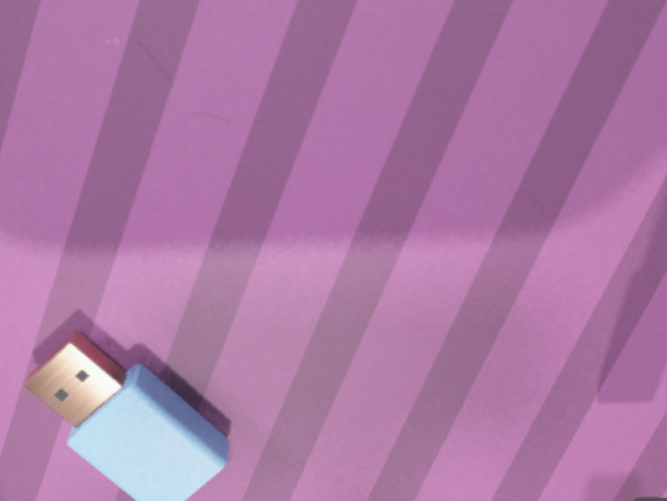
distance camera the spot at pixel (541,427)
15.1 cm from the camera.
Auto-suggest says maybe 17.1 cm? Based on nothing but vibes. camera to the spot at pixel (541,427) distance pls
Depth: 15.1 cm.
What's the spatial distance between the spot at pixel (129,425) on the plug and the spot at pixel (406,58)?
Roughly 7.6 cm.
